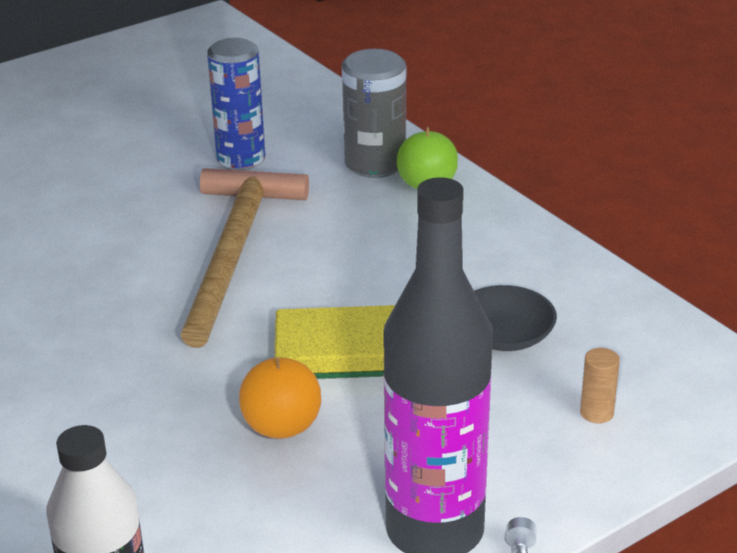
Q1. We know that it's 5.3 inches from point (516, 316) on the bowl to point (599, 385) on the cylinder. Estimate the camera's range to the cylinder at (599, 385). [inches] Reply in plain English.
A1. Relative to the camera, the cylinder at (599, 385) sits at a depth of 38.9 inches.

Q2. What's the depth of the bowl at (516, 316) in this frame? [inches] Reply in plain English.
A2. The bowl at (516, 316) has a depth from the camera of 43.6 inches.

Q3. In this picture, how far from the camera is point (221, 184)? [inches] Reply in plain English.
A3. The distance from the camera to point (221, 184) is 49.3 inches.

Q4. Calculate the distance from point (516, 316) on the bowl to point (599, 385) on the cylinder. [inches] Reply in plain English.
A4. Straight-line distance, point (516, 316) on the bowl to point (599, 385) on the cylinder: 5.3 inches.

